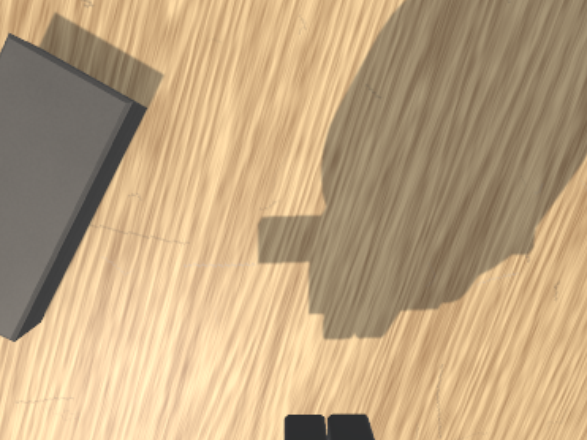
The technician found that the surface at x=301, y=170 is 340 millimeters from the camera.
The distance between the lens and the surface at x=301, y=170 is 340 millimeters.
